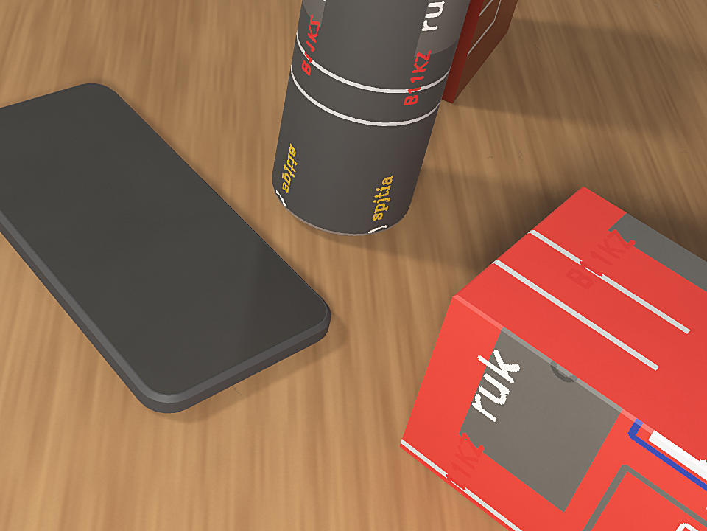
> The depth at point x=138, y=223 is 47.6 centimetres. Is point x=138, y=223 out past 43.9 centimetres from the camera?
yes
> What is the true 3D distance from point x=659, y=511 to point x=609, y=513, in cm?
about 2 centimetres
